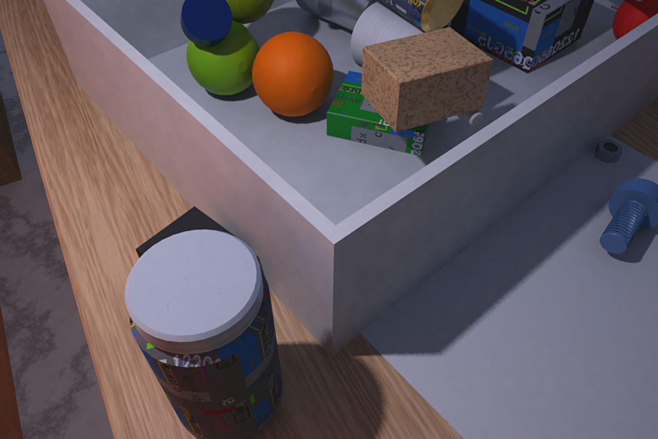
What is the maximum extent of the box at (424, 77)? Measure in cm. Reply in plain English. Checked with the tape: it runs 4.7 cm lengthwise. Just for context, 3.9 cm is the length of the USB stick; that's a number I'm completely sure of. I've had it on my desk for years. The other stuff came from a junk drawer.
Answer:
It's 4.7 cm.
